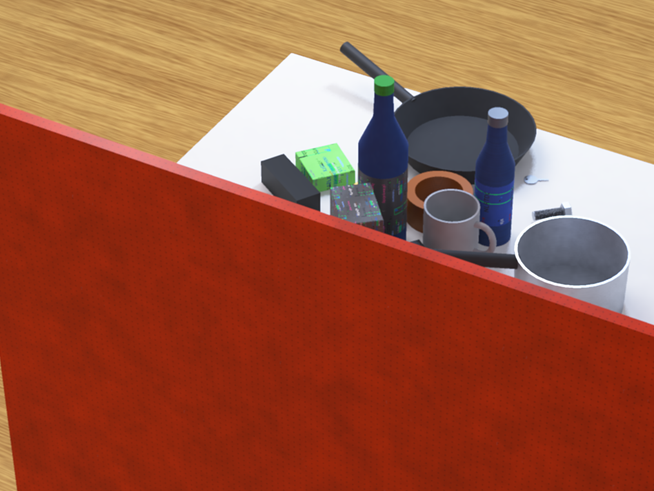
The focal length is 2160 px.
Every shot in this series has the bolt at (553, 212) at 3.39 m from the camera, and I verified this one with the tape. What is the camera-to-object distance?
3.39 m
